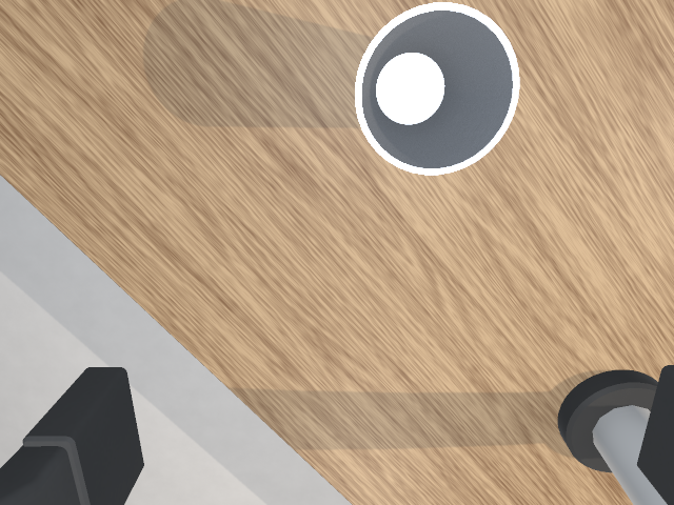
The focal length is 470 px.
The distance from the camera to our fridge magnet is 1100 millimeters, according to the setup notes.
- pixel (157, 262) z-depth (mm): 359
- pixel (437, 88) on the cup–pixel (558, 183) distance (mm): 109
